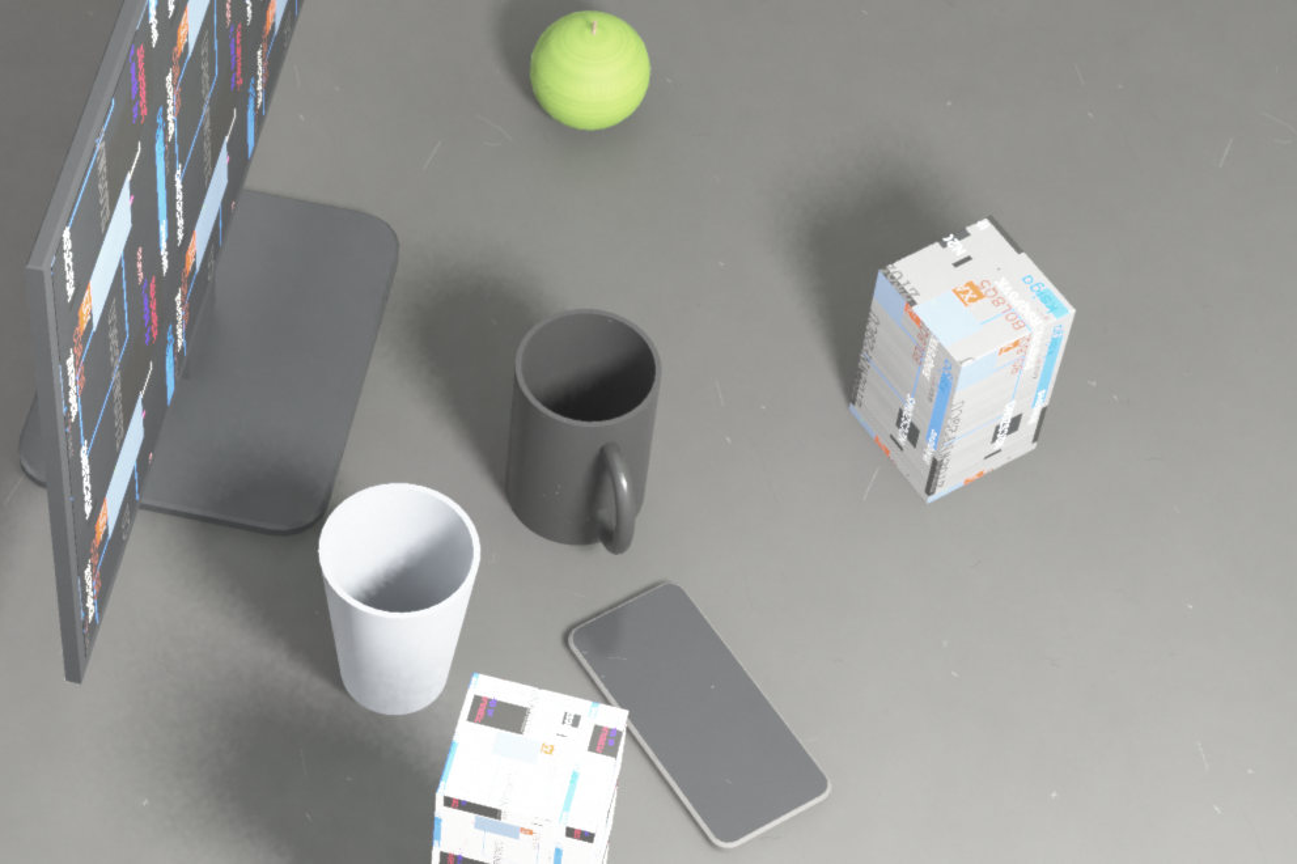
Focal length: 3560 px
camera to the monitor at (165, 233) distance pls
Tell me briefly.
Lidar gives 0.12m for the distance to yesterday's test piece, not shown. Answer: The range from the camera to the monitor at (165, 233) is 1.72m.
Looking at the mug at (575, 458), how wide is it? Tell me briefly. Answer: The physical width of the mug at (575, 458) comes out to 0.07m.
